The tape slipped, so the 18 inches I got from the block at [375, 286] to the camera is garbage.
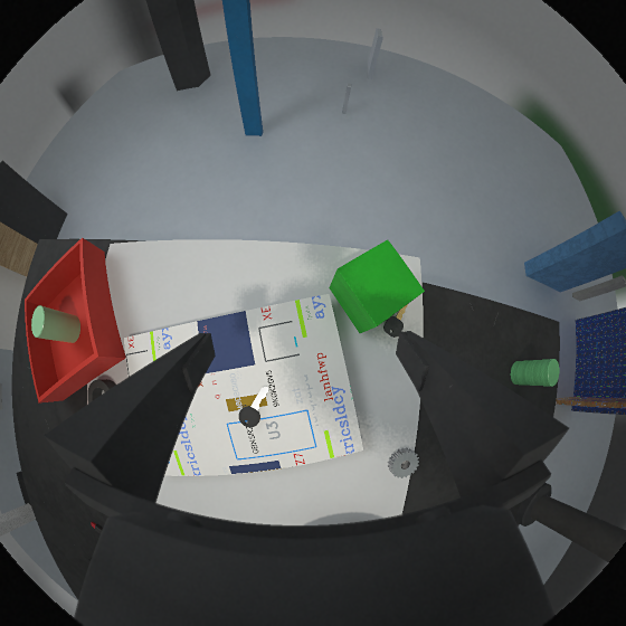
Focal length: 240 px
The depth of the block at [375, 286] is 8 inches.
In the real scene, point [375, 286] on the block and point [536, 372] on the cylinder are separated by 10 inches, point to point.
